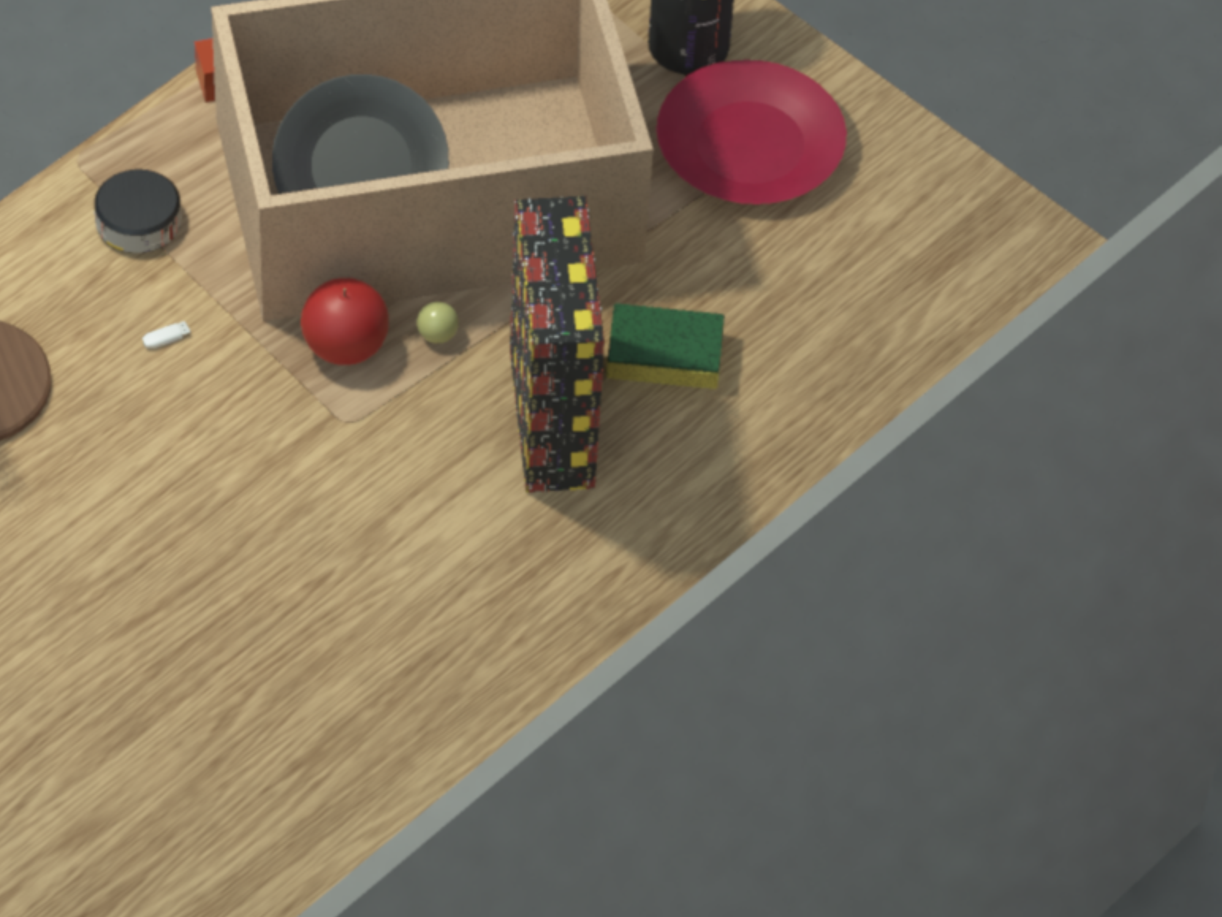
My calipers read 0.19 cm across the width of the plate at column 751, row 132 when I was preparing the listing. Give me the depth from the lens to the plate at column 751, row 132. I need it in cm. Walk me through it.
0.19 cm can't be right, so I'll go by the picture.
Physical span ≈ 18.8 cm
Opposite edges: (657, 132), (846, 132)
Span in the image = 846 - 657 = 189 px
Focal length ≈ 4510 px
Distance = focal length × physical span / span in the image = 4510 × 18.8 / 189 = 448.6 cm
